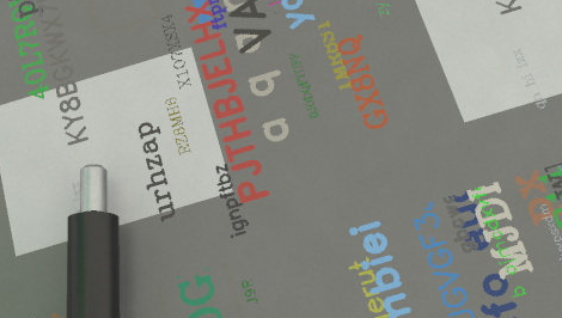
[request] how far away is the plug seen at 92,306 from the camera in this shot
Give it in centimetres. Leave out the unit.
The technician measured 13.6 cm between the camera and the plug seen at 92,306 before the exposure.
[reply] 13.6
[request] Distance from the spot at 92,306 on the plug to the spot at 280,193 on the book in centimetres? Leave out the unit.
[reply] 4.7
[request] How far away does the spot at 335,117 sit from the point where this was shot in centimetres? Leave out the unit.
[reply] 15.8
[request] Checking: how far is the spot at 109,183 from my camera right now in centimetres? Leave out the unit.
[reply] 15.5
